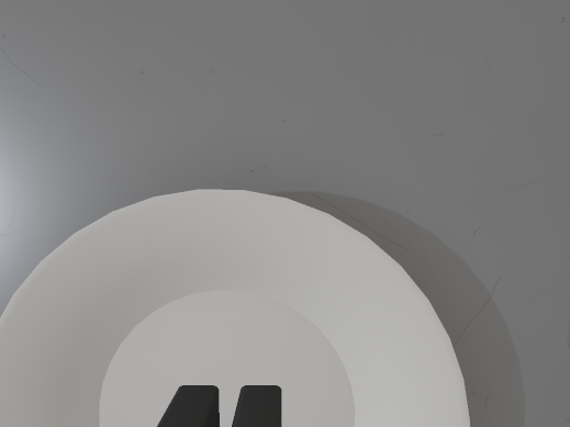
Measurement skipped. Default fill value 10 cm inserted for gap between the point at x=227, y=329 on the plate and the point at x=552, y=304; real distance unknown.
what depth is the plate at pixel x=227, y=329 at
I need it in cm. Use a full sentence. Seen from the camera, the plate at pixel x=227, y=329 lies at a depth of 19 cm.
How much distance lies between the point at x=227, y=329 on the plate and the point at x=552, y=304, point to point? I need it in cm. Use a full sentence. Going straight from the point at x=227, y=329 on the plate to the point at x=552, y=304 covers 14 cm.
